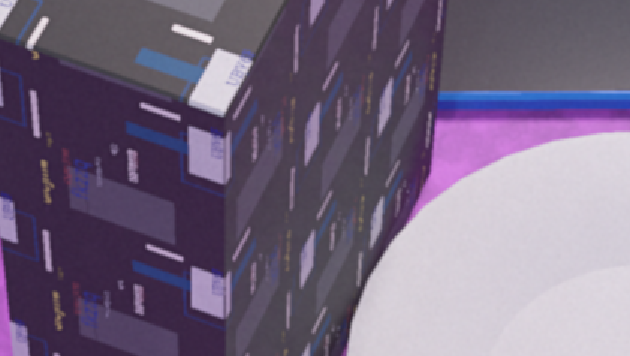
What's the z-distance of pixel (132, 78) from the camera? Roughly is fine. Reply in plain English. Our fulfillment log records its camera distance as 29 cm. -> 29 cm from the camera.
